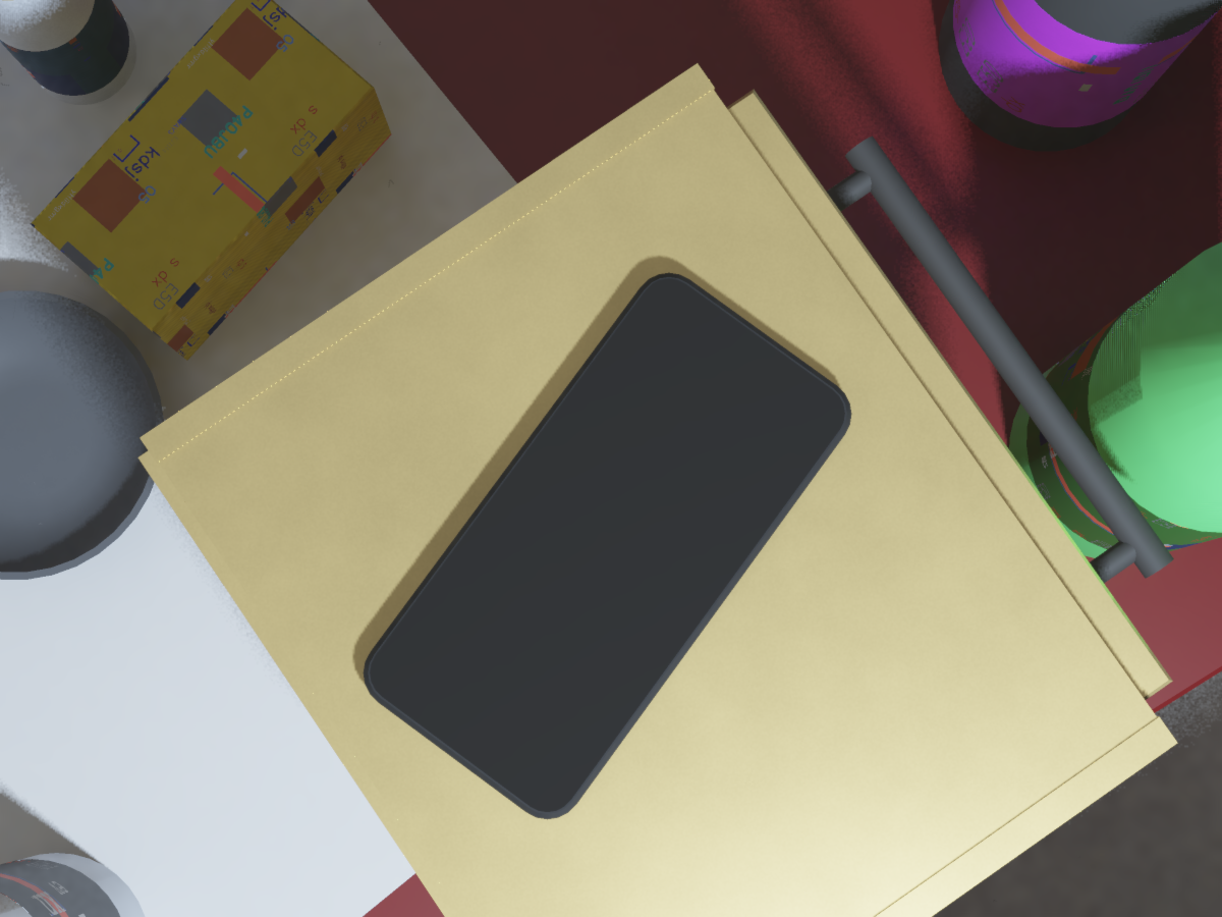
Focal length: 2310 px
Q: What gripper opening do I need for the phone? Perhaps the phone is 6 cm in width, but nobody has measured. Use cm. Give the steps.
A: Depth: about 63.9 cm
Opposite edges: (505, 468), (710, 620)
Span in pixels = sqrt((710 - 505)^2 + (620 - 468)^2) = 255 px
Physical span = depth * span in pixels / focal length = 63.9 * 255 / 2310 = 7.1 cm
